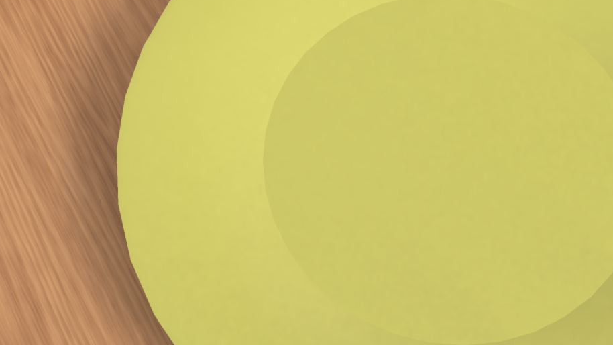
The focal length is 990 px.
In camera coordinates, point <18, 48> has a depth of 383 mm.
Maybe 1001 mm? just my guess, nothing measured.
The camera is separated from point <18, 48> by 383 mm.
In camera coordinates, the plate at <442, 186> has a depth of 354 mm.
